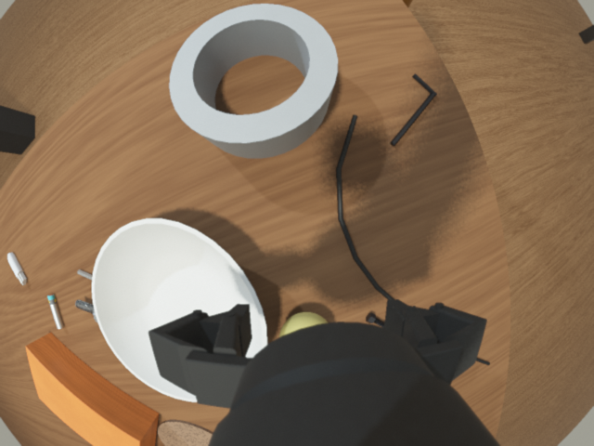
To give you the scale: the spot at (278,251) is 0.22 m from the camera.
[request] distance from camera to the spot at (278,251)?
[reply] Depth: 0.22 m.
